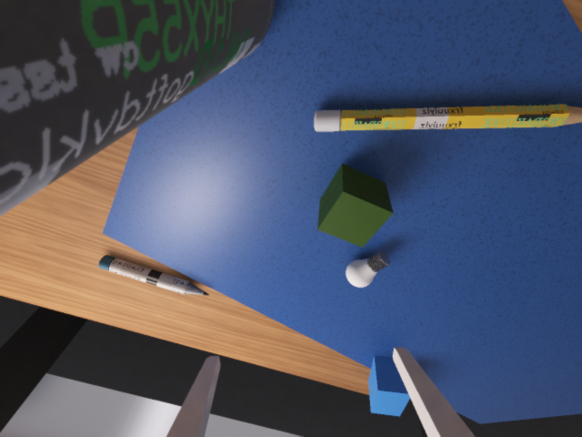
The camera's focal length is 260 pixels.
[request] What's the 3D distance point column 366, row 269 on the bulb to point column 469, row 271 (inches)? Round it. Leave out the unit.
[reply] 3
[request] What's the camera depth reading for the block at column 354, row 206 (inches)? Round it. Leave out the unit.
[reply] 6
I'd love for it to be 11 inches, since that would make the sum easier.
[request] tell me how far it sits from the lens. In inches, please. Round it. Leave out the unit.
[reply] 6
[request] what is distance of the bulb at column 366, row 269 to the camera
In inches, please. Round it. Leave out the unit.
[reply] 8
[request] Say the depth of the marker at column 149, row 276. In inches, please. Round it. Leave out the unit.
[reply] 10
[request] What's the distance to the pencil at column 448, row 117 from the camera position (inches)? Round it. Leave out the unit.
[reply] 5
